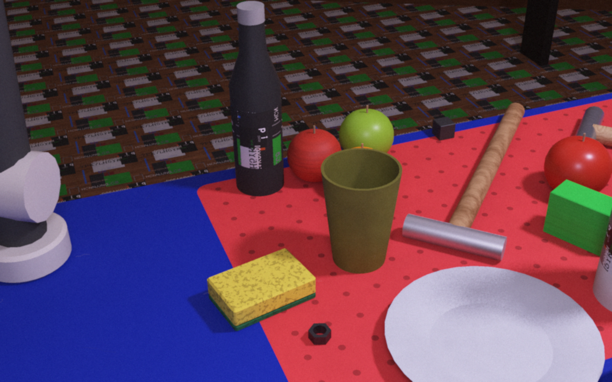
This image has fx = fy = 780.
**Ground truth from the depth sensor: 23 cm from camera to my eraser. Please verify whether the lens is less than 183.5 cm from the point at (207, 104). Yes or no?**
no

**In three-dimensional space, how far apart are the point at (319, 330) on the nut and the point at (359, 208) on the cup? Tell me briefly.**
roughly 12.5 cm

